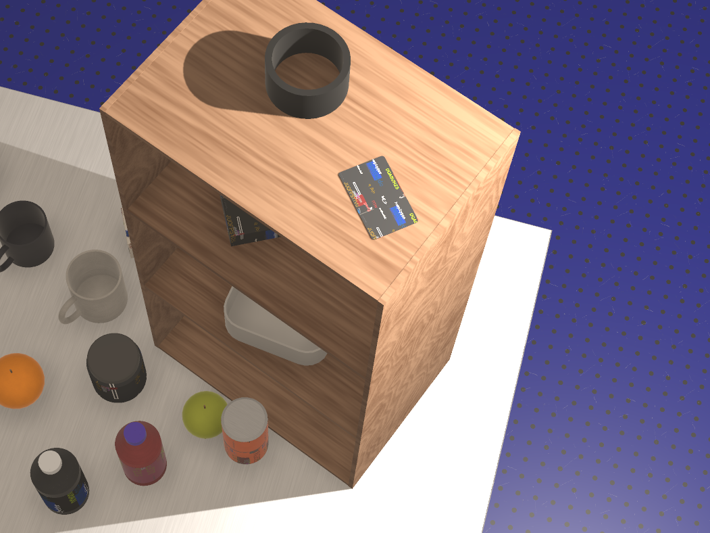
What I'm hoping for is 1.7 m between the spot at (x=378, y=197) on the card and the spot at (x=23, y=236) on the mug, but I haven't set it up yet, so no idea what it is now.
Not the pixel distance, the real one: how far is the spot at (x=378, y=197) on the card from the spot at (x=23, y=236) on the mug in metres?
about 0.9 m
